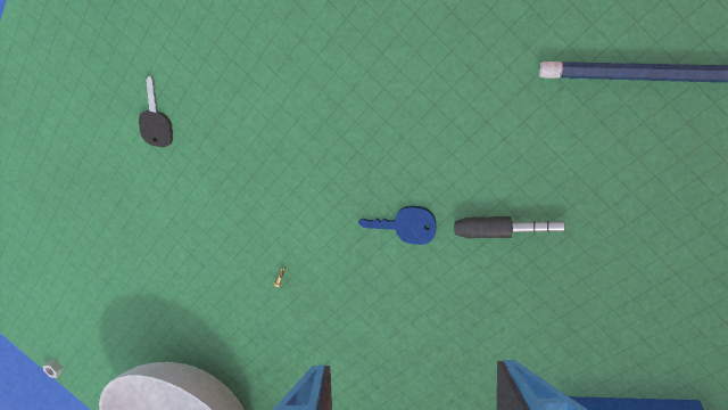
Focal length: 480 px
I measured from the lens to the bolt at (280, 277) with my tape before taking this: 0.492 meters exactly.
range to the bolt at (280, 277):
0.492 meters
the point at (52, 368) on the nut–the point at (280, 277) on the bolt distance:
0.429 meters
